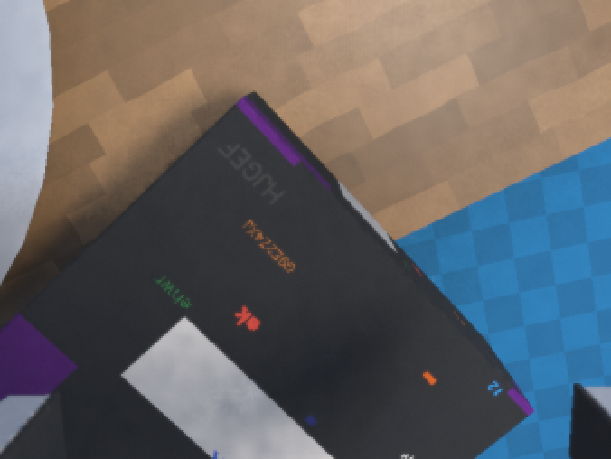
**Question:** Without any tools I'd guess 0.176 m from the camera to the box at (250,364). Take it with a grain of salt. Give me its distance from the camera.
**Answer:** 0.186 m

